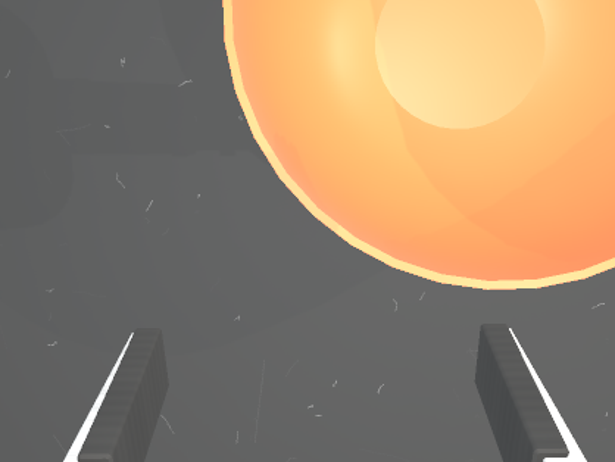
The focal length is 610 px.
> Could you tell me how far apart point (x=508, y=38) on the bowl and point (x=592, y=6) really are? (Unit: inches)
1.5
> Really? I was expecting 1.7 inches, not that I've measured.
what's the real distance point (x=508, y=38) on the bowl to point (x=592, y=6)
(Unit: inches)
1.5
